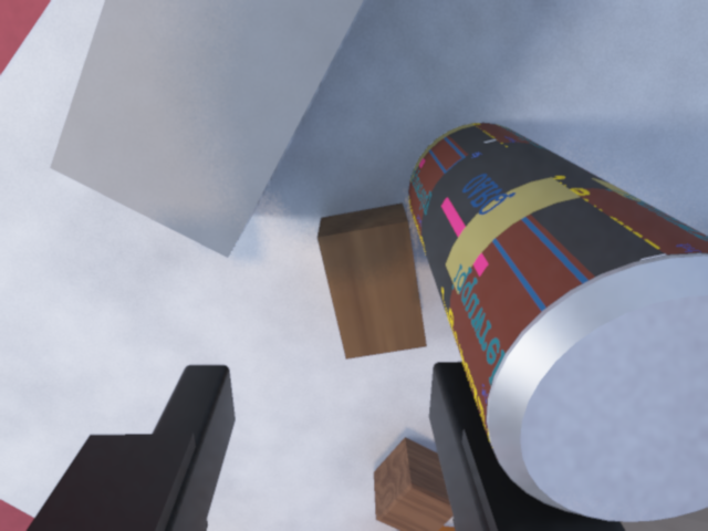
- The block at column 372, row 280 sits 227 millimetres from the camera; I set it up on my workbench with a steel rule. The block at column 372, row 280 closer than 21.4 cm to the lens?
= No
